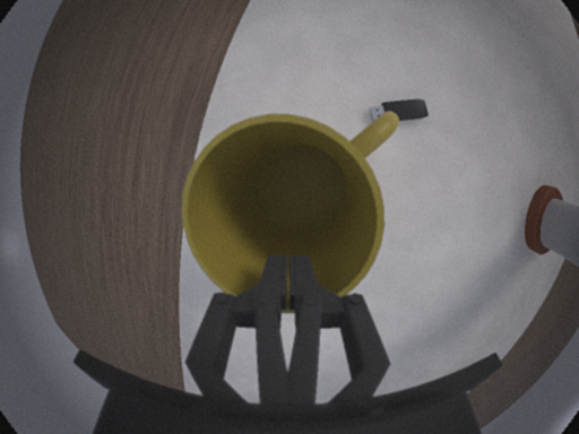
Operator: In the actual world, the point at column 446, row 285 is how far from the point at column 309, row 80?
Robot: Approx. 251mm.
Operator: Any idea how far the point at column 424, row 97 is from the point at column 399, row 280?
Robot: Approx. 179mm.
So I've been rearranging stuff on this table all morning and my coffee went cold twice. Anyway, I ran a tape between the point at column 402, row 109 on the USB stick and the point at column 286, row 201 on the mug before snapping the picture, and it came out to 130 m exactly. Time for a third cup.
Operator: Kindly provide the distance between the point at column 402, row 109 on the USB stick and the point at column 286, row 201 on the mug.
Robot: It looks closer to 130mm, so I'd double-check that 130 m.
